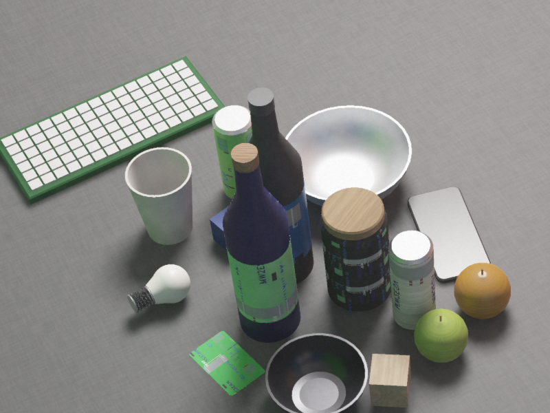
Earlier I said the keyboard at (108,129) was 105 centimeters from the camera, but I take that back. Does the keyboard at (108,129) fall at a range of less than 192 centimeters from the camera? Nope
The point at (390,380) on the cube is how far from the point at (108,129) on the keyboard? 59 centimeters
